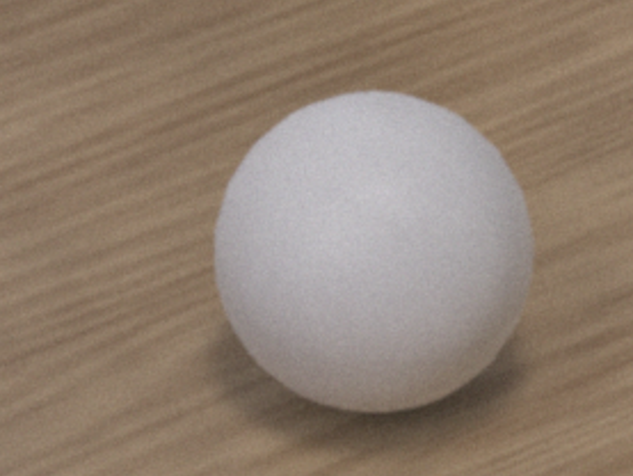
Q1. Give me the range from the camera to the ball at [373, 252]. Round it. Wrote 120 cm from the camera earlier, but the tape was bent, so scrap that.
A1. 90 cm.

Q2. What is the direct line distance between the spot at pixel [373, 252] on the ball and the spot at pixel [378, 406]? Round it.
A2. 3 cm.

